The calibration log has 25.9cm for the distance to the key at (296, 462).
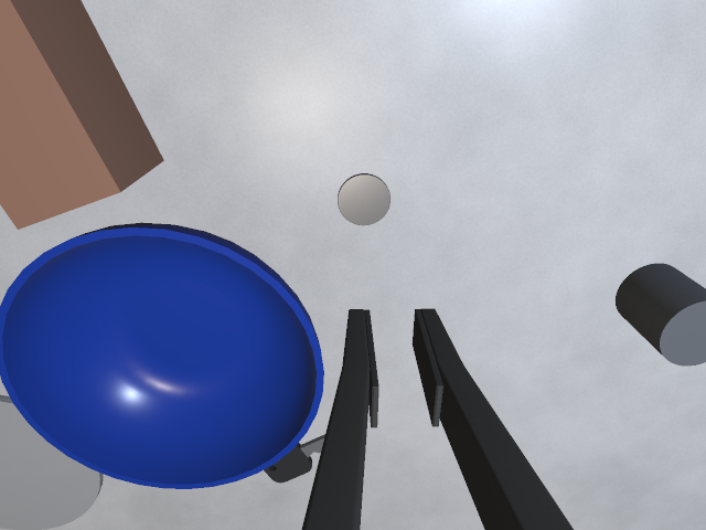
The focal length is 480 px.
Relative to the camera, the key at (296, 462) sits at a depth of 25.9cm.
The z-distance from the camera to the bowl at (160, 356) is 22.6cm.
